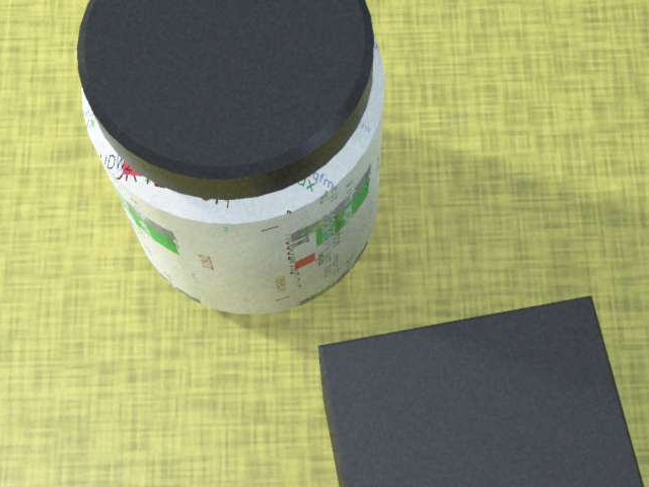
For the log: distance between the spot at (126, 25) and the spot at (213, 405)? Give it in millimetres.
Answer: Straight line: 113 mm.
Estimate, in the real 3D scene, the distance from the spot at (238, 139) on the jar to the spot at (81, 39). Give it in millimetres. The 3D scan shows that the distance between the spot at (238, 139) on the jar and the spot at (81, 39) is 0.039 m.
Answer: It comes to 39 mm.
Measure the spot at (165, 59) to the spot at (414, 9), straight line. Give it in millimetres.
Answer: Straight line: 122 mm.
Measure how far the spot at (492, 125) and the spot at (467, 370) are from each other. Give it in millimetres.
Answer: Straight line: 99 mm.
